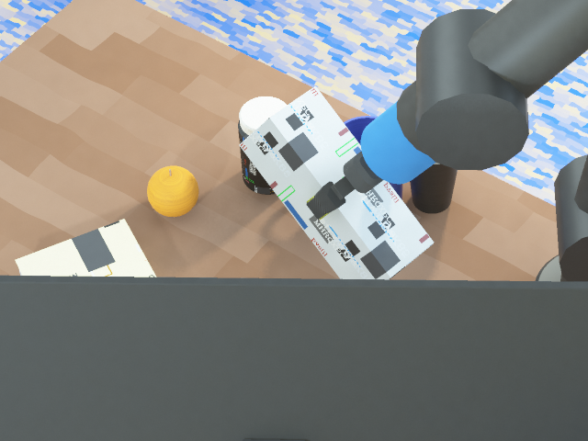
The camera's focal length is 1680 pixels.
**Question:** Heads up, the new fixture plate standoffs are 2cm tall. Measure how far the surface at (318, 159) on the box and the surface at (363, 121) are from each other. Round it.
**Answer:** Around 25cm, point to point.

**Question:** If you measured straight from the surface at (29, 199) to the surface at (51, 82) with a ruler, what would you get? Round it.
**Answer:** Around 20cm.

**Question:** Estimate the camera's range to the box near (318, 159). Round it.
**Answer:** The depth is 175cm.

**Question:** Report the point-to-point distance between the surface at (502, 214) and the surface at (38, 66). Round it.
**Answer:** I get 65cm.

